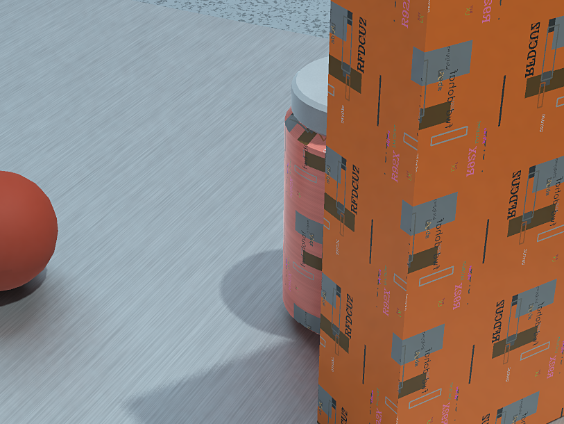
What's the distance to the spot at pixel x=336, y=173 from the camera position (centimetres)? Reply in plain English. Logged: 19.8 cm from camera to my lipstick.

Depth: 45.7 cm.

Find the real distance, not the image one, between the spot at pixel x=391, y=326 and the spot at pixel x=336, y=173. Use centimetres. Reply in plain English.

I get 6.2 cm.

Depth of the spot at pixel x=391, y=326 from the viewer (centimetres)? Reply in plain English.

45.3 cm, roughly.

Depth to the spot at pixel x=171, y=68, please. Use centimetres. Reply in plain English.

Depth: 85.4 cm.

